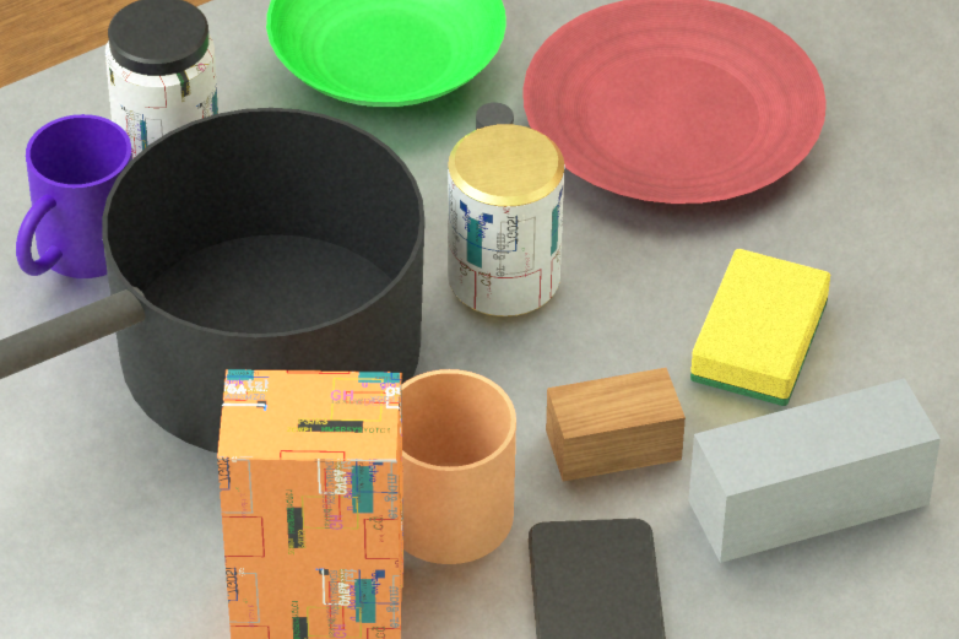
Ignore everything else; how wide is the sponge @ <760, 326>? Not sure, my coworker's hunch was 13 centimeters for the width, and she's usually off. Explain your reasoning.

Distance ≈ 200.3 cm
Edge pixels: (711, 307), (810, 345)
Apparent size = √((810 - 711)² + (345 - 307)²) = 106 px
Focal length ≈ 3140 px
Physical size = distance × apparent size / focal length = 200.3 × 106 / 3140 = 6.8 cm
